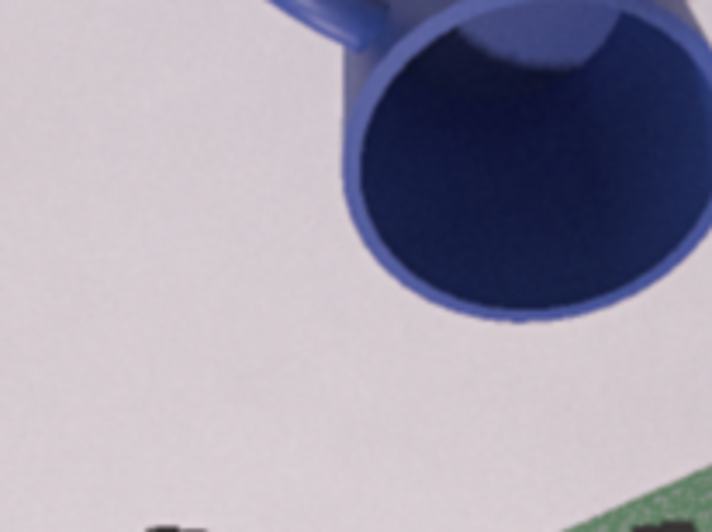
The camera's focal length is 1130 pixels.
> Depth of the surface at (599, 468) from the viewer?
around 351 millimeters
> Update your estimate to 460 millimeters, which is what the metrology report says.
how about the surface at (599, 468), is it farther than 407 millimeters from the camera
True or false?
true
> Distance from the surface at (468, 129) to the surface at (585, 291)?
around 84 millimeters
